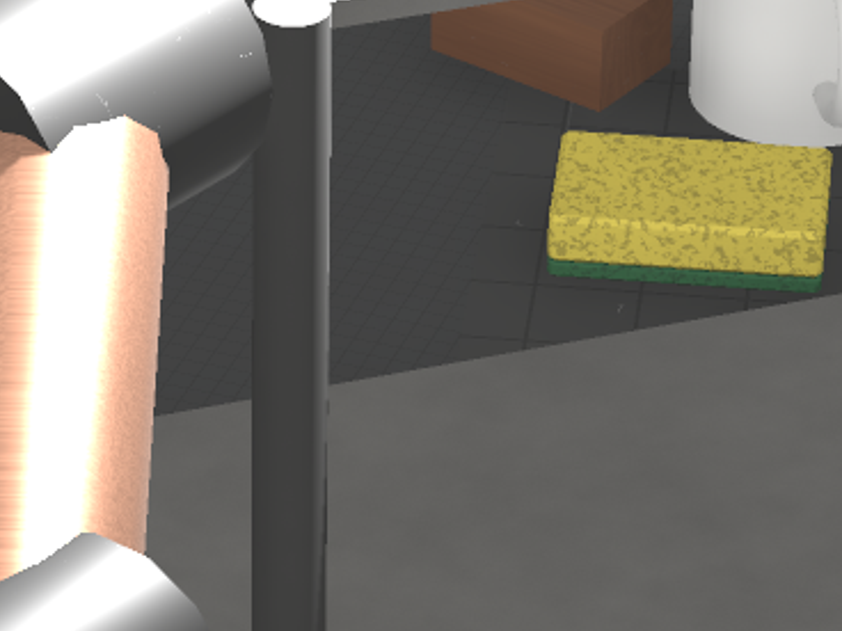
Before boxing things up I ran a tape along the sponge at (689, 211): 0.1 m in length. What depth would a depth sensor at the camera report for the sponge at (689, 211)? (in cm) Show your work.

True span ≈ 10.0 cm (given)
Edge pixels: (553, 202), (827, 221)
Span in the image = √((827 − 553)² + (221 − 202)²) = 275 px
Focal length ≈ 6420 px
Distance = focal length × true span / span in the image = 6420 × 10.0 / 275 = 233.5 cm
